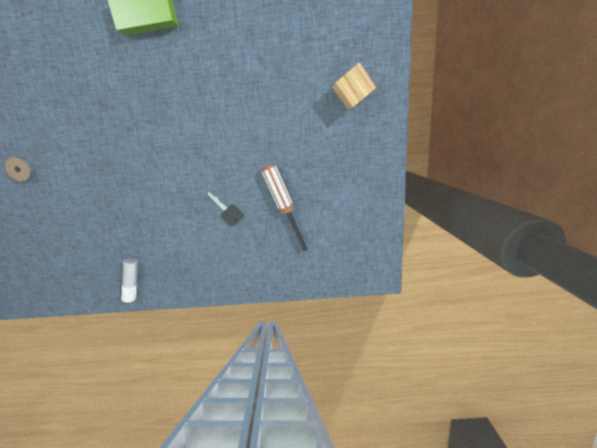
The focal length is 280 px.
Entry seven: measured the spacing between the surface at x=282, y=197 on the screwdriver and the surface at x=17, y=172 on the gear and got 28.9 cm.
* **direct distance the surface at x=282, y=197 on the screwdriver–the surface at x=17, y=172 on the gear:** 28.9 cm
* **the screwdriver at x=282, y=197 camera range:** 30.8 cm
